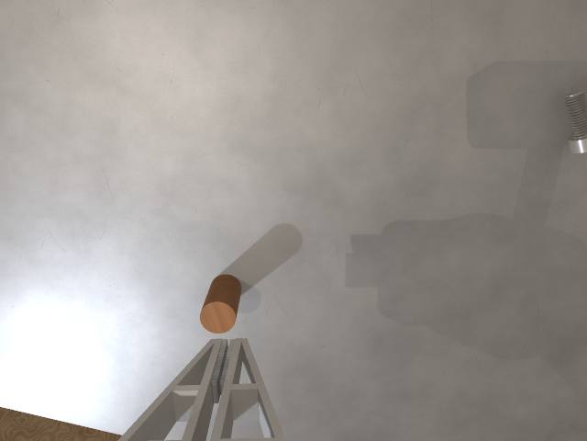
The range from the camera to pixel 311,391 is 14 inches.
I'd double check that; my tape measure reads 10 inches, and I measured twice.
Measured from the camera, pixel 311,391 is 10 inches away.
